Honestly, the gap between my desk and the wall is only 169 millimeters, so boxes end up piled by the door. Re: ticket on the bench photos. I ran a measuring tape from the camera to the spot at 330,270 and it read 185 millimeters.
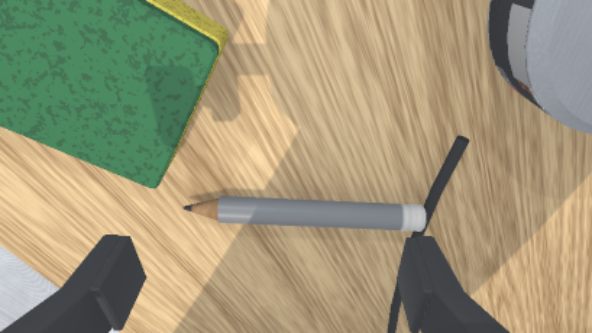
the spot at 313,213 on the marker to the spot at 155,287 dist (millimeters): 107
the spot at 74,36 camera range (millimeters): 100
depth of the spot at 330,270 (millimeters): 185
